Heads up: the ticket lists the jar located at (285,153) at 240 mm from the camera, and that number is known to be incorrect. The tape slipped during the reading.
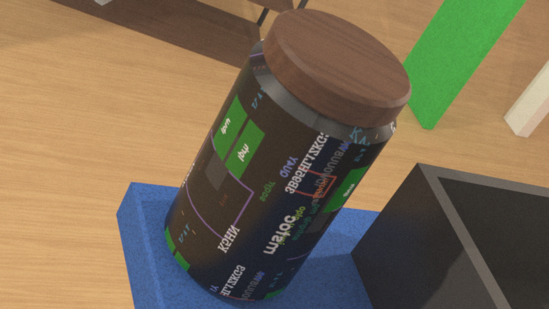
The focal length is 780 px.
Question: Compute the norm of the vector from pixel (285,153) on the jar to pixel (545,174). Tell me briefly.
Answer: It comes to 2614 mm.

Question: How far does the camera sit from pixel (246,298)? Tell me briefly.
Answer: 385 mm or so.

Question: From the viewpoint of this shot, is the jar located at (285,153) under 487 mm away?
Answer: yes

